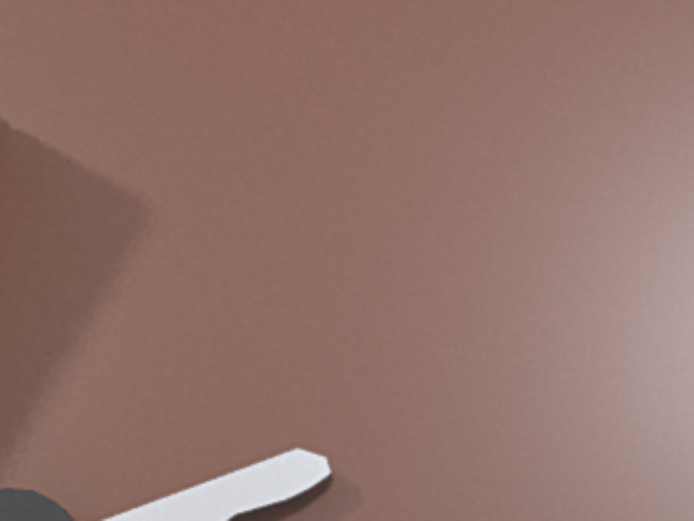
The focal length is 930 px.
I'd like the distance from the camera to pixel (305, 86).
165 millimeters.
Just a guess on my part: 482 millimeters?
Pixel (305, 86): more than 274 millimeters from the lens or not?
No.
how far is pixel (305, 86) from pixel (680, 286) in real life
73 millimeters.
